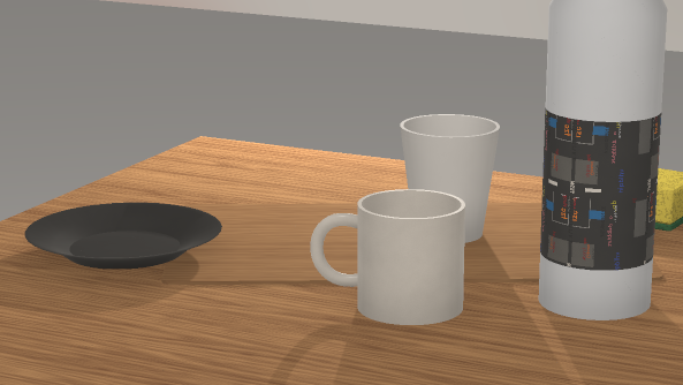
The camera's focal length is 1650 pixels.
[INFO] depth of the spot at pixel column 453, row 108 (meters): 5
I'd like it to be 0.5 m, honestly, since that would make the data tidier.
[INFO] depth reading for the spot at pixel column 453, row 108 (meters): 5
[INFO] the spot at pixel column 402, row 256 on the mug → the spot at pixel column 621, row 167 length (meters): 0.2
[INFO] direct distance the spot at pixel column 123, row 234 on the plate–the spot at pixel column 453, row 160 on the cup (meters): 0.3
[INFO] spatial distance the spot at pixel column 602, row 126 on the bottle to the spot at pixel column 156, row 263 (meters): 0.4
